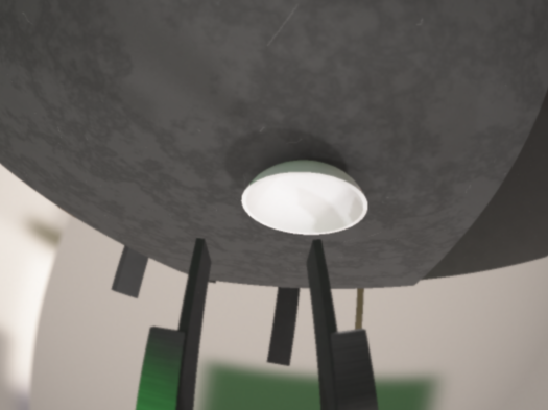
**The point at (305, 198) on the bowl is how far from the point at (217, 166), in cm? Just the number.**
7.9

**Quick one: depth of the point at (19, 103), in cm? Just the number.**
11.3

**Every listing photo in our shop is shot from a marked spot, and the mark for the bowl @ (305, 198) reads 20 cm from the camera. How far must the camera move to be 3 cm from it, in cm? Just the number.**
17

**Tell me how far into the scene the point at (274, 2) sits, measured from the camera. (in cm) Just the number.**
7.1

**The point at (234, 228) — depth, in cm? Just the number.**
29.5

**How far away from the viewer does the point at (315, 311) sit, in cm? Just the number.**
9.4

